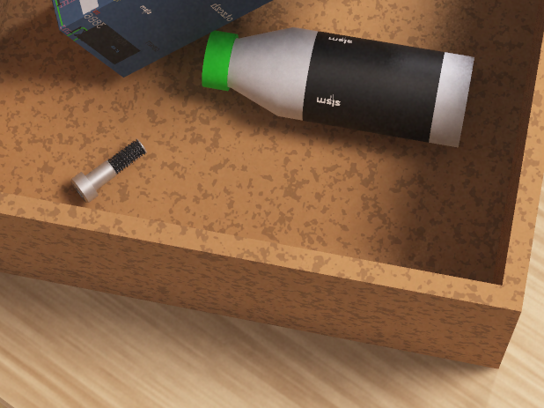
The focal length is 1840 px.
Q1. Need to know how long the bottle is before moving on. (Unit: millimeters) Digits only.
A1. 134

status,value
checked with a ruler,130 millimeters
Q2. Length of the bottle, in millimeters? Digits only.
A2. 130

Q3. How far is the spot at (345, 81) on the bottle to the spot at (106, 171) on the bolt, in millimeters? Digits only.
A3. 128

